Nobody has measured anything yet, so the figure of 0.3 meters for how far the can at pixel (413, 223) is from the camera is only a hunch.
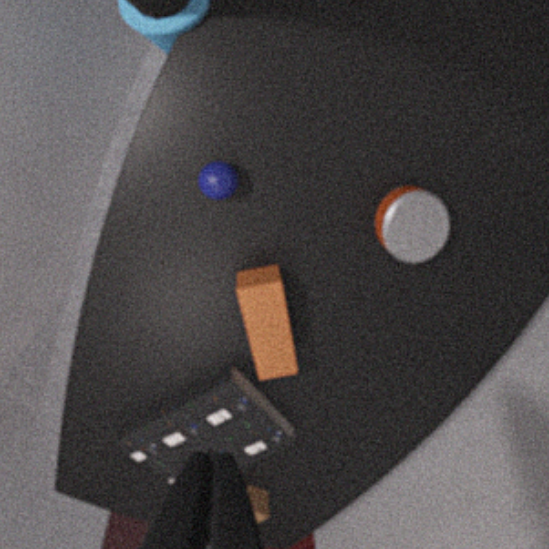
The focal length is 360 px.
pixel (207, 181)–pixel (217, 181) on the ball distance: 0.011 meters
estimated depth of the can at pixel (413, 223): 0.374 meters
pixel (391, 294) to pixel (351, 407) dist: 0.201 meters
